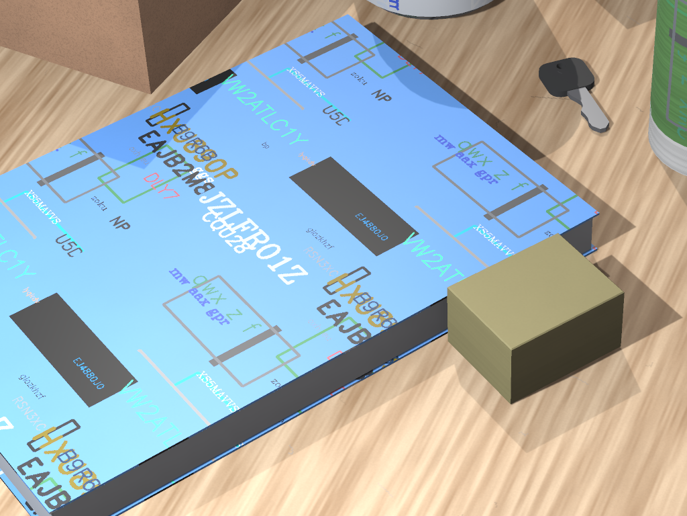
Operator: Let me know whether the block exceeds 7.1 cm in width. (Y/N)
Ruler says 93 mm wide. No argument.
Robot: Y
